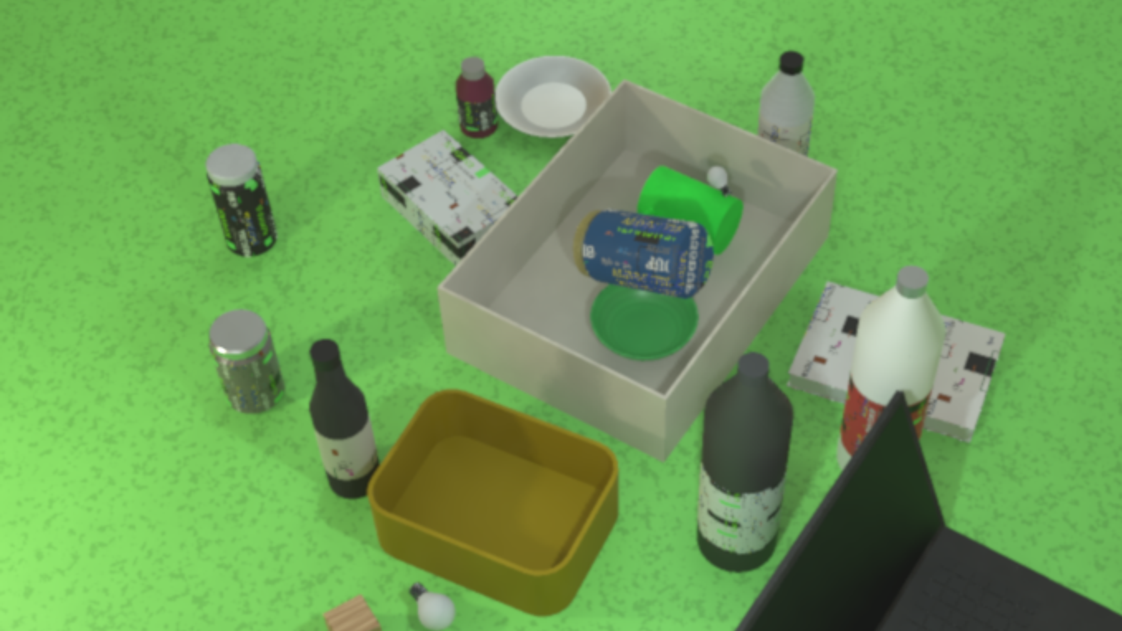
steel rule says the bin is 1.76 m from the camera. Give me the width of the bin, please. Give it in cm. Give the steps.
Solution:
Depth ≈ 176.0 cm (from the question)
Opposite edges: (387, 454), (603, 544)
Size in pixels = √((603 − 387)² + (544 − 454)²) = 234 px
Focal length ≈ 1650 px
Physical size = depth × size in pixels ÷ focal length = 176.0 × 234 ÷ 1650 = 25.0 cm
